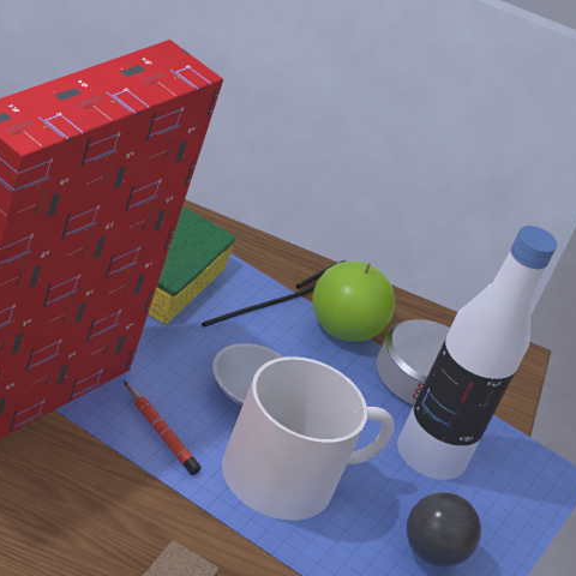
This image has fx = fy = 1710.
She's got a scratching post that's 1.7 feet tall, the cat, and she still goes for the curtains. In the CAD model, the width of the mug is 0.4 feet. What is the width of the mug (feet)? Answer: 0.4
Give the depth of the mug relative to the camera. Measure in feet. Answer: 4.1
